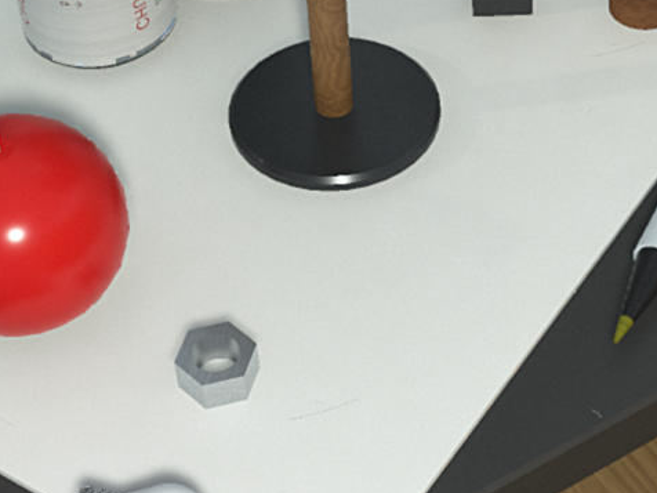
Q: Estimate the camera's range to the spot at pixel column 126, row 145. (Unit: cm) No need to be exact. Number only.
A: 76
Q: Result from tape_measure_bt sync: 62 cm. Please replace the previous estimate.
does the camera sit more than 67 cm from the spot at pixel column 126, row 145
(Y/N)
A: N
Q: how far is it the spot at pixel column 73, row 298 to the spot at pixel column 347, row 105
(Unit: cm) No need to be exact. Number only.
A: 12
